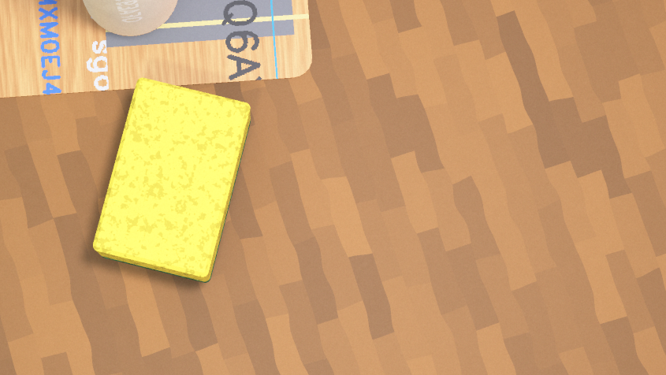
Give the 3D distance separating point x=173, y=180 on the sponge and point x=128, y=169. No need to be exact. Just about 2 cm.
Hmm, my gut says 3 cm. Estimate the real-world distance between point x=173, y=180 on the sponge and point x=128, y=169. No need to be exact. About 2 cm apart.
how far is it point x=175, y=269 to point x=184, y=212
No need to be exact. Approximately 3 cm.
